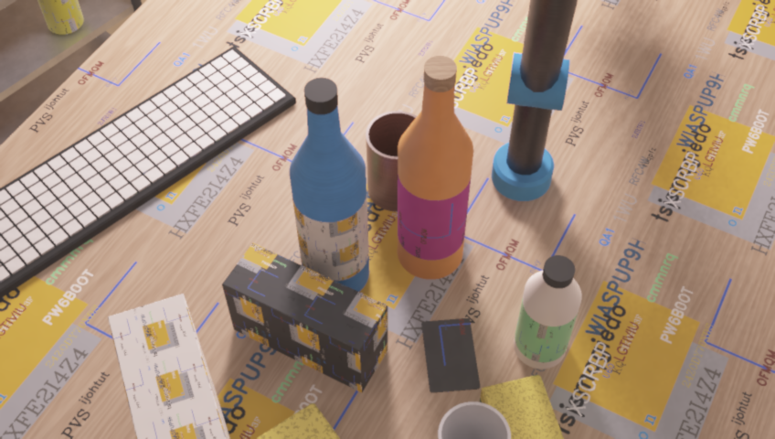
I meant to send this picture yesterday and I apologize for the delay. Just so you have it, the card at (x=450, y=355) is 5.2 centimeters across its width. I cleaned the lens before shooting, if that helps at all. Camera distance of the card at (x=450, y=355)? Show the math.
Actual size = 5.2 cm (your figure)
Endpoints: (426, 358), (474, 352)
Size in the image = √((474 - 426)² + (358 - 352)²) = 48 px
Focal length ≈ 980 px
Distance from the camera = focal length × actual size / size in the image = 980 × 5.2 / 48 = 106.2 cm
